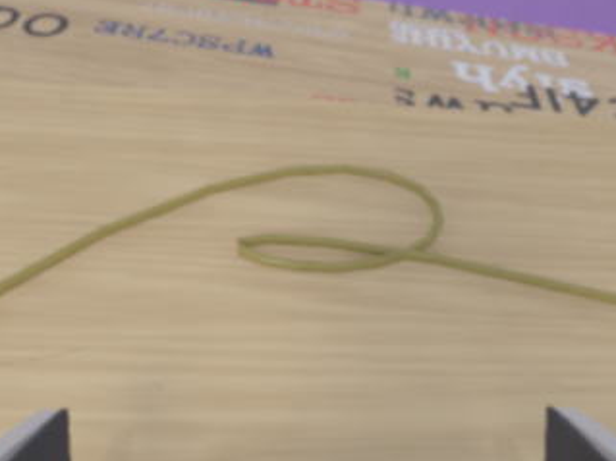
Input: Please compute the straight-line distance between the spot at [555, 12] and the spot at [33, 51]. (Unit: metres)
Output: 2.539 m
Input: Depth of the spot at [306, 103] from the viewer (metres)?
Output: 0.34 m
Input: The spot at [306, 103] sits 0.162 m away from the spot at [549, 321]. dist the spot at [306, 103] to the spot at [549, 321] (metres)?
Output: 0.162 m
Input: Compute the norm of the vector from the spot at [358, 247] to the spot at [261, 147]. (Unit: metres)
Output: 0.077 m
